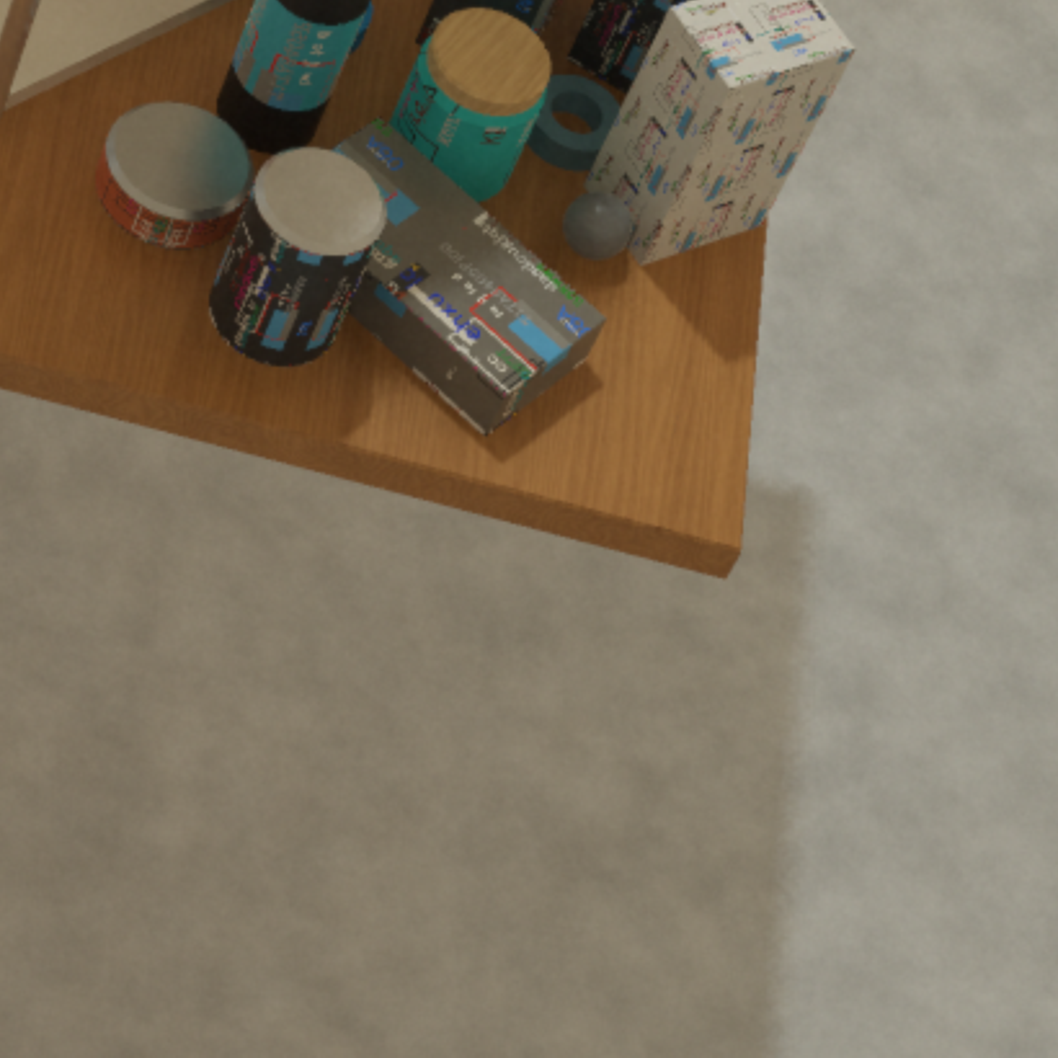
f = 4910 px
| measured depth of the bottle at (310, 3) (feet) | 8.9 |
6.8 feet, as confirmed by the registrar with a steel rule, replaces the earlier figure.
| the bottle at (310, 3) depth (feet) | 6.8 |
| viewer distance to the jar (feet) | 6.9 |
